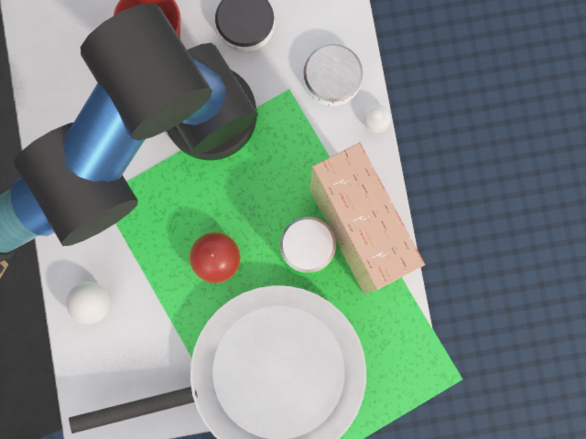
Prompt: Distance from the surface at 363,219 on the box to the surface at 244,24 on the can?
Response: about 38.2 cm

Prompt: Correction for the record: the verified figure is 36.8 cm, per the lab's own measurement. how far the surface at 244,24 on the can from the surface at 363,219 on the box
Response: 36.8 cm

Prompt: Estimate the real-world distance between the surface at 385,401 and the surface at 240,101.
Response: about 44.9 cm

